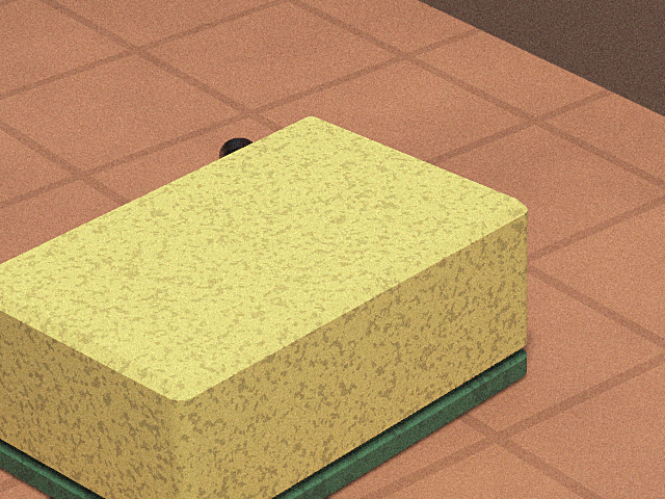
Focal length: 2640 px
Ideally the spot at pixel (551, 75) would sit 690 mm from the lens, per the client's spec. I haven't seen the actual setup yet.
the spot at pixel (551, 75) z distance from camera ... 660 mm
